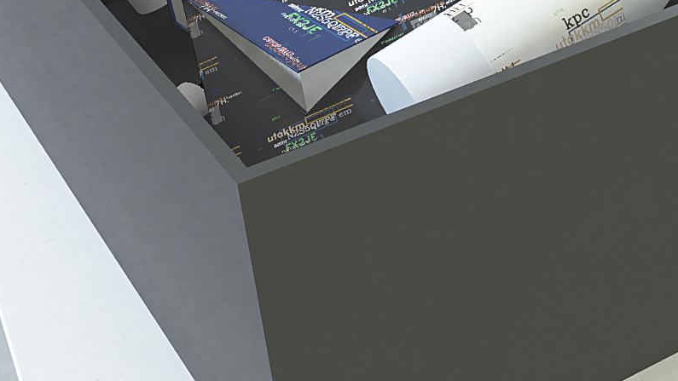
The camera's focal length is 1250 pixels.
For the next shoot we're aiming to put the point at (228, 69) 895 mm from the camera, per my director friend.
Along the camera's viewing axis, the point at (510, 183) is 556 mm out.
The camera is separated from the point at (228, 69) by 707 mm.
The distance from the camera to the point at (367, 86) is 668 mm.
